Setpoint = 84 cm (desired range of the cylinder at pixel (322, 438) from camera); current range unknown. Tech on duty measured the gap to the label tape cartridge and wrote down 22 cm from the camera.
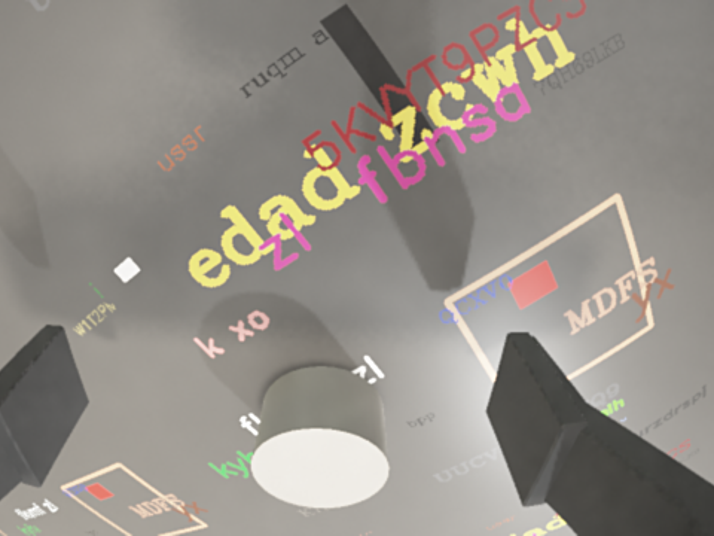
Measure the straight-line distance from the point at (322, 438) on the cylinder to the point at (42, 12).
roughly 13 cm
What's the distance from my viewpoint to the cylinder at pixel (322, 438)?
roughly 10.6 cm
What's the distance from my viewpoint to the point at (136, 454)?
roughly 14.7 cm
